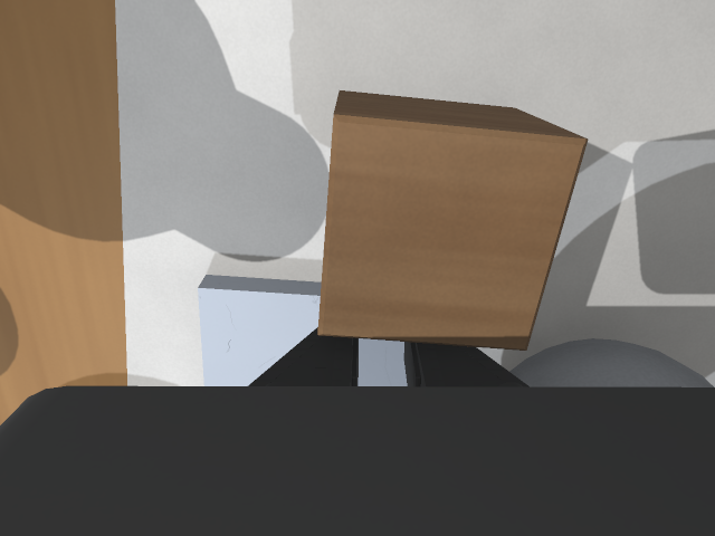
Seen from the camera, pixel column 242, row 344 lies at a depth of 5.5 in.
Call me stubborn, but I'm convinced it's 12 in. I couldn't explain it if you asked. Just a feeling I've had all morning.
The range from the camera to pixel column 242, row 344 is 5.5 in.
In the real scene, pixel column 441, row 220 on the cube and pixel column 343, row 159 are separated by 0.8 in, point to point.
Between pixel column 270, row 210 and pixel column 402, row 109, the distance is 2 in.
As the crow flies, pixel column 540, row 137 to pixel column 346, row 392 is 2.1 in.
